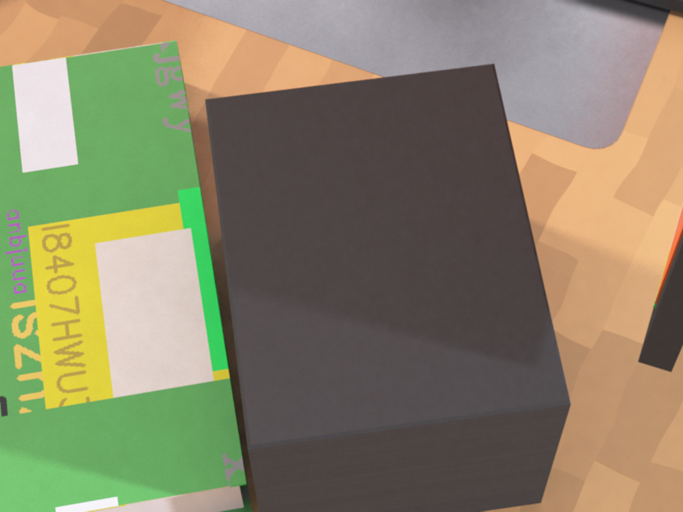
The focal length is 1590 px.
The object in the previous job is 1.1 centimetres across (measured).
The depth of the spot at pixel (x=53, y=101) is 48.4 centimetres.
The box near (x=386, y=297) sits 39.5 centimetres from the camera.
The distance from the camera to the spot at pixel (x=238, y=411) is 46.2 centimetres.
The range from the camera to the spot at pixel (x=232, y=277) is 39.8 centimetres.
